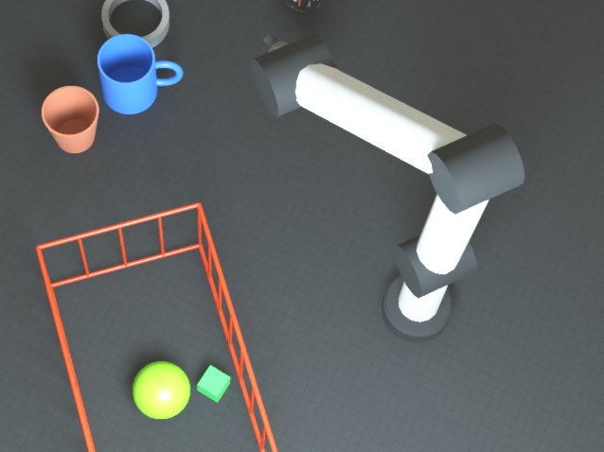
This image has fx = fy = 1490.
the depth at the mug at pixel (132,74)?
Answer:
2.08 m
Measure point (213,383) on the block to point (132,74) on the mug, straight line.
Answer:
0.47 m
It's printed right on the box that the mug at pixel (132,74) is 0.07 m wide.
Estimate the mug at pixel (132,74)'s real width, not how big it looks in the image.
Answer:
0.07 m
